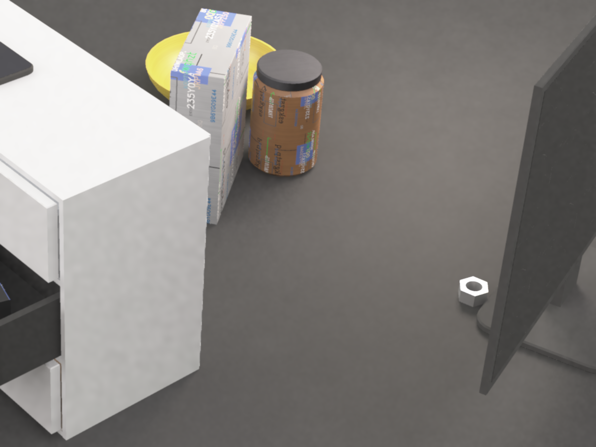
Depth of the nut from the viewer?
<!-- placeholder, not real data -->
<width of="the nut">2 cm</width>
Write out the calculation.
Actual span ≈ 3.4 cm
Endpoints: (458, 291), (487, 291)
Apparent span = 487 − 458 = 29 px
Focal length ≈ 1660 px
Depth = focal length × actual span ÷ apparent span = 1660 × 3.4 ÷ 29 = 194.6 cm
